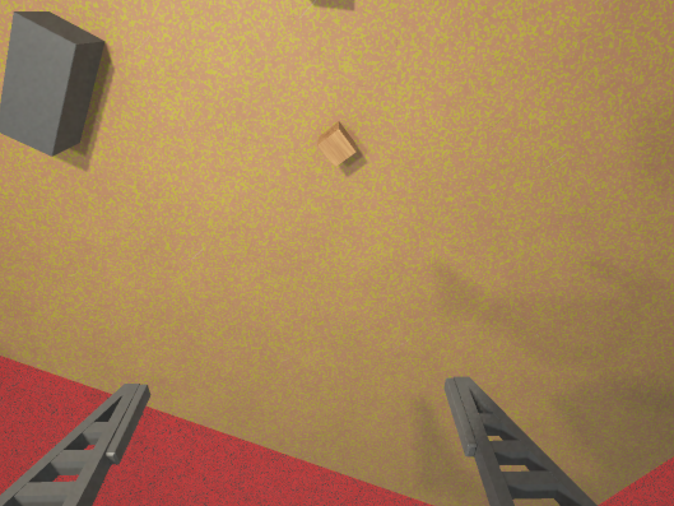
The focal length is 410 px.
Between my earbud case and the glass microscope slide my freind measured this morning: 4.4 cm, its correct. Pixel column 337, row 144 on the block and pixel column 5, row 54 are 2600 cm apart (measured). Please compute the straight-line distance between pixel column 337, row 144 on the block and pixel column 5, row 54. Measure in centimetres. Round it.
About 29 cm, going by the photo. Is 2600 cm a typo?

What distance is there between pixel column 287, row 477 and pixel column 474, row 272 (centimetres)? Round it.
216 cm.

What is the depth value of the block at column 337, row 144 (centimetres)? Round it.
35 cm.

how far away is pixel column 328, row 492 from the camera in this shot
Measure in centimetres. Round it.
229 cm.

